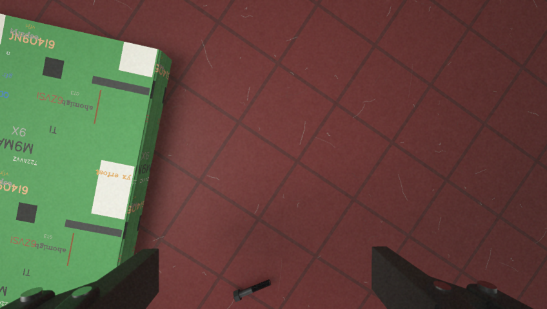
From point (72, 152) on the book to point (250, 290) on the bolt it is 14 cm.
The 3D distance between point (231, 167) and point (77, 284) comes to 11 cm.
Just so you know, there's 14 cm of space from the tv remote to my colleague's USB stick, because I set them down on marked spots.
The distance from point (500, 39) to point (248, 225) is 21 cm.
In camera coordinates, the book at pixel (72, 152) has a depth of 12 cm.
